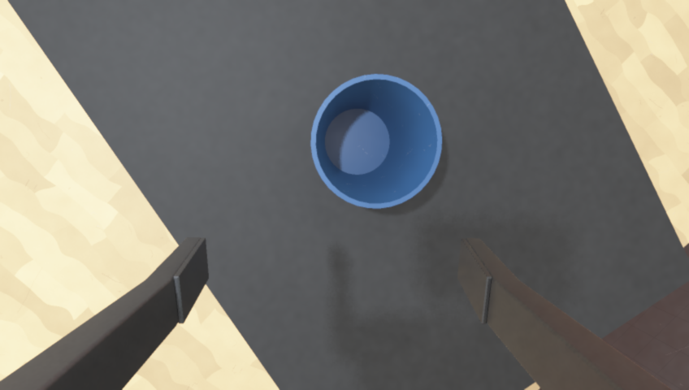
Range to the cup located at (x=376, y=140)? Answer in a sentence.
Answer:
I'd say 14.3 in.
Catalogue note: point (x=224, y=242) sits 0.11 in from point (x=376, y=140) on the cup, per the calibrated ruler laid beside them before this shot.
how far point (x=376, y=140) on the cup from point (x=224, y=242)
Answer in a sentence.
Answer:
I think there's been a mix-up: it looks like 5.6 in, not 0.11 in.
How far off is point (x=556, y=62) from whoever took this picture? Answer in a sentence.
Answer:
I'd say 14.9 in.
